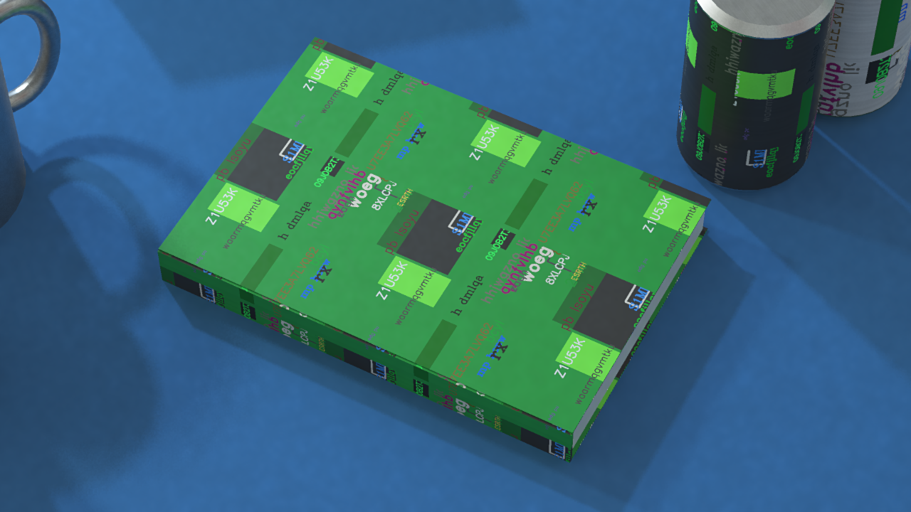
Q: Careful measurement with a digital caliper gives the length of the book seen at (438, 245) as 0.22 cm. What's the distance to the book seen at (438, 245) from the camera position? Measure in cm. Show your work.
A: 0.22 cm can't be right, so I'll go by the picture.
Real size: about 21.8 cm
Edge pixels: (233, 148), (645, 333)
Apparent size = sqrt((645 - 233)^2 + (333 - 148)^2) = 452 px
Focal length: about 2590 px
Depth = focal length * real size / apparent size = 2590 * 21.8 / 452 = 124.9 cm
